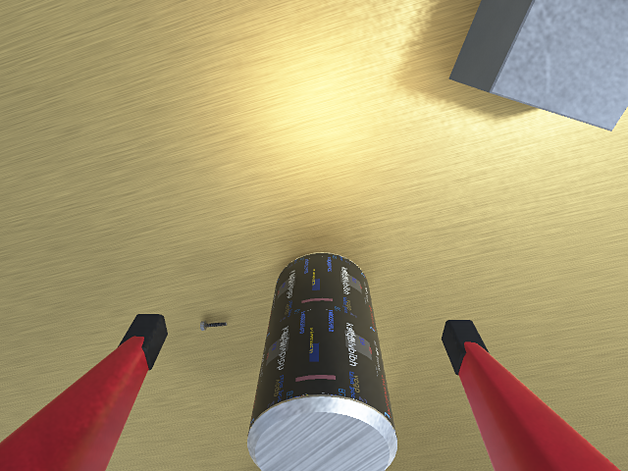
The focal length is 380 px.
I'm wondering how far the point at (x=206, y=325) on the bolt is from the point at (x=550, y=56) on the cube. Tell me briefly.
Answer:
Roughly 0.259 m in a straight line.
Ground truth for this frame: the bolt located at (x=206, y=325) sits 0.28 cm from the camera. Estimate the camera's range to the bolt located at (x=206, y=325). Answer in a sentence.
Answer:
Roughly 0.283 m. The 0.28 cm figure must have the wrong number or unit.
